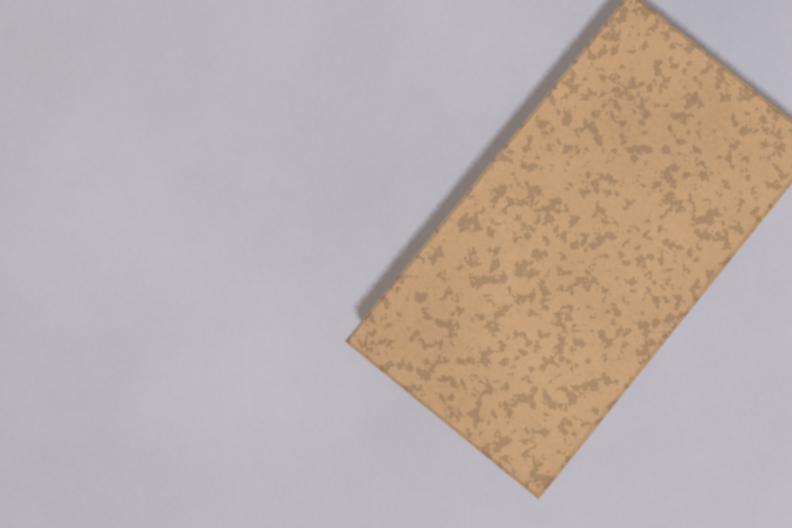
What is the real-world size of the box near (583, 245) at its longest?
0.09m
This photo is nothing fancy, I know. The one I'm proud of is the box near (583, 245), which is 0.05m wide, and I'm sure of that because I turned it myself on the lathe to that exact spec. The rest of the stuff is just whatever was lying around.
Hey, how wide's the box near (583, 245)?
0.05m
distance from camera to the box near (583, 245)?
0.38m
